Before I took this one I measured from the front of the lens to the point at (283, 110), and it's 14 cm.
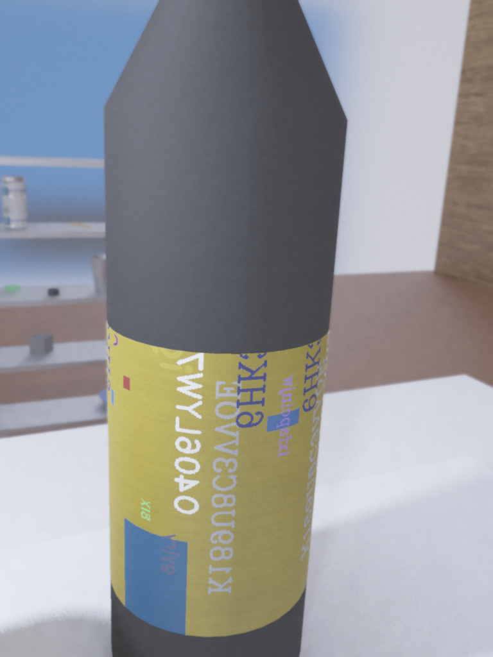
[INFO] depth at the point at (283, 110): 14 cm
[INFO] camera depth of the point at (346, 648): 21 cm
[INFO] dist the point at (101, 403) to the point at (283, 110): 141 cm
